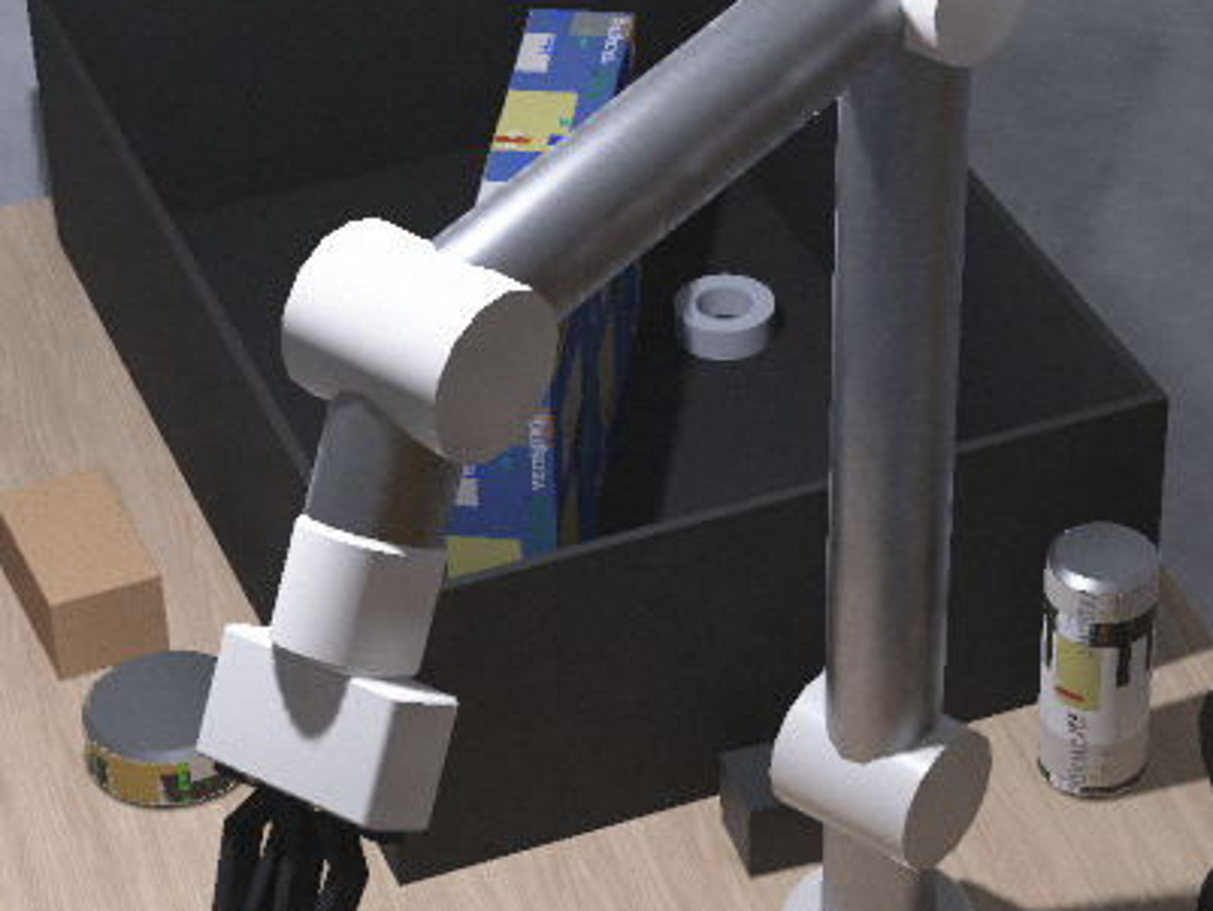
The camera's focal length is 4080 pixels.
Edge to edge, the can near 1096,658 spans 0.05 m.
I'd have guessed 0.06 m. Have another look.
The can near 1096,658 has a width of 0.05 m.
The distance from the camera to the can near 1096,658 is 1.92 m.
